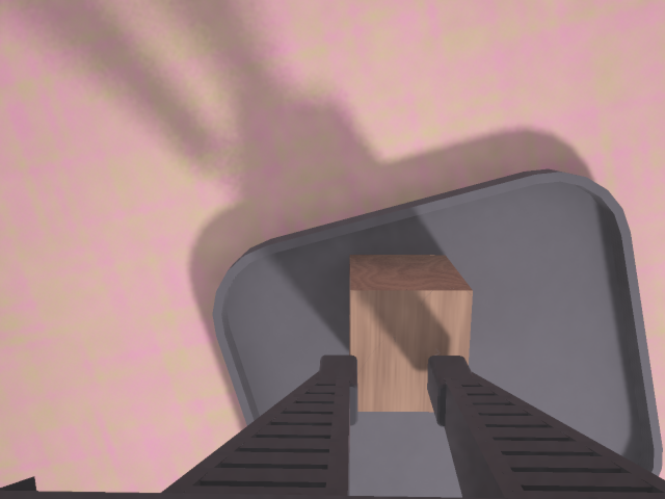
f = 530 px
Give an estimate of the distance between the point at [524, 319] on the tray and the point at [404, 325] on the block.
About 60 millimetres.
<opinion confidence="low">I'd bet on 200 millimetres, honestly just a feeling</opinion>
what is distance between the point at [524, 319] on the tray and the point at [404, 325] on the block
60 millimetres
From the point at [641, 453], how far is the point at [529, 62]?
Close to 141 millimetres.
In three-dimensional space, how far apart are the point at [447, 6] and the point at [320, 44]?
They're about 39 millimetres apart.
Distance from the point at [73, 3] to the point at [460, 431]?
Close to 161 millimetres.
